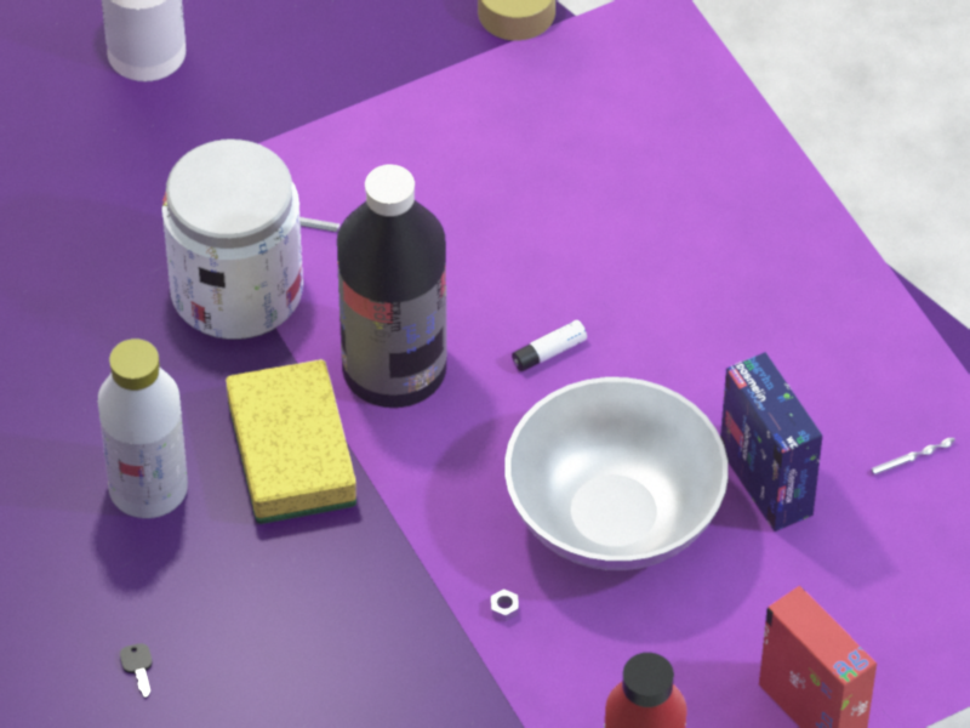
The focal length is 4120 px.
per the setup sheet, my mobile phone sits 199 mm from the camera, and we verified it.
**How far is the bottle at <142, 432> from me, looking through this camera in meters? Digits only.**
2.56

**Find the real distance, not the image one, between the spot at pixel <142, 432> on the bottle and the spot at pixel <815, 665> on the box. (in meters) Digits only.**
0.44

